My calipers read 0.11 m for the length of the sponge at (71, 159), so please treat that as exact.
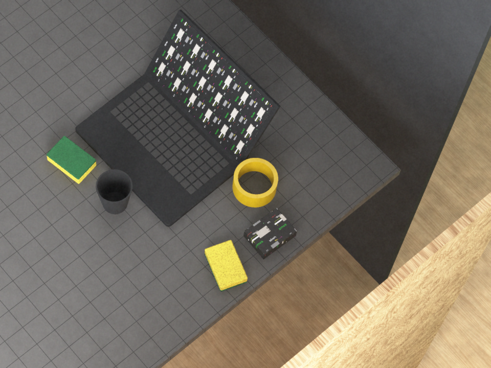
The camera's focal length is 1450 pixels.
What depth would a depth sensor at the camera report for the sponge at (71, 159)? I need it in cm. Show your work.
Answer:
Real span: about 11.0 cm (as stated)
Edge pixels: (54, 146), (88, 173)
Apparent span = sqrt((88 - 54)^2 + (173 - 146)^2) = 43 px
Distance = focal length * real span / apparent span = 1450 * 11.0 / 43 = 370.9 cm
